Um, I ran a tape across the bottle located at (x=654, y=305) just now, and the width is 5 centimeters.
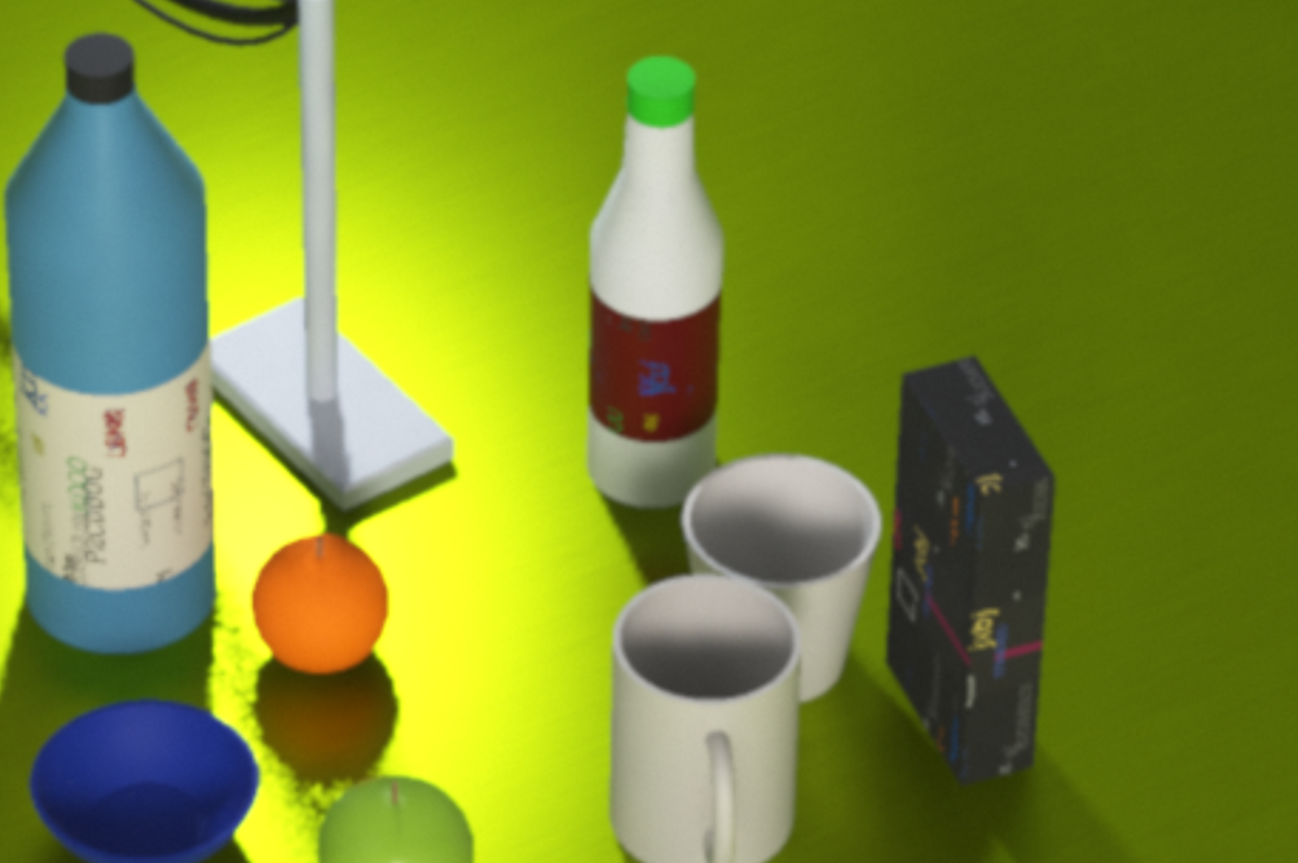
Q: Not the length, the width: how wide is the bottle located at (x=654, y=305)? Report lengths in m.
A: 0.05 metres
